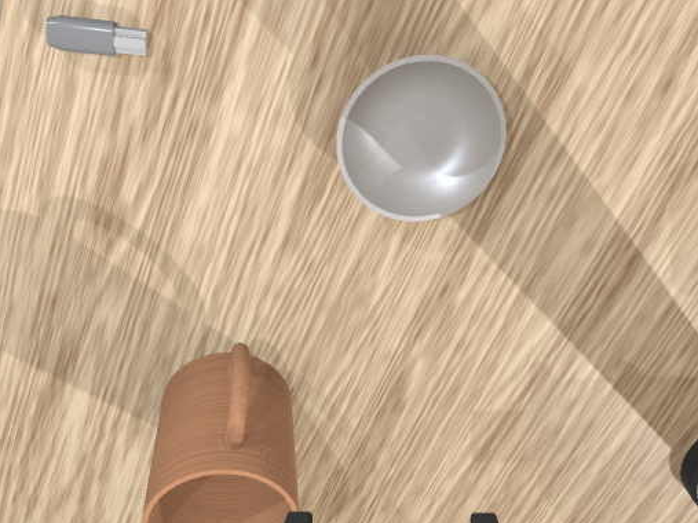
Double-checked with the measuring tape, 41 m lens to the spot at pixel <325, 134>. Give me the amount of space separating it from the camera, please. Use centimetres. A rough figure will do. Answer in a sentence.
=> Roughly 41 centimeters. The 41 m figure must have the wrong number or unit.
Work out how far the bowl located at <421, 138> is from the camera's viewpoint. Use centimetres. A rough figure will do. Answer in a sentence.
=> The depth is 42 centimeters.
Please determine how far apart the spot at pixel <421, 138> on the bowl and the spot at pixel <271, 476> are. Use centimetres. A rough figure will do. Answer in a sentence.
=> My estimate is 20 centimeters.
